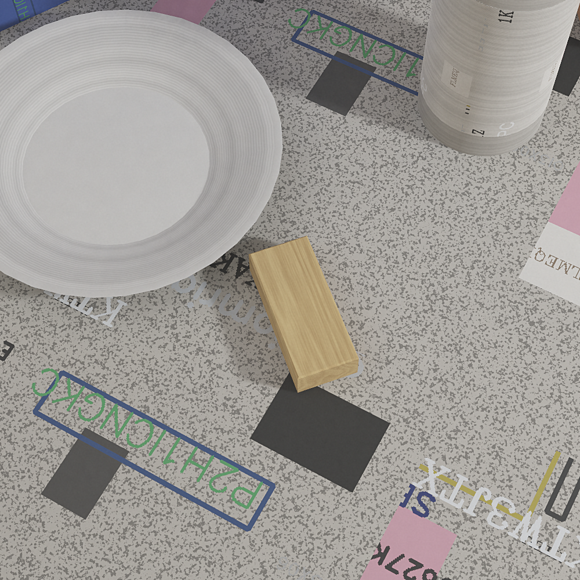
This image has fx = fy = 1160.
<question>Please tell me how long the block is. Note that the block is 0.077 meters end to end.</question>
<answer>0.077 meters.</answer>
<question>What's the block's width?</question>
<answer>0.034 meters.</answer>
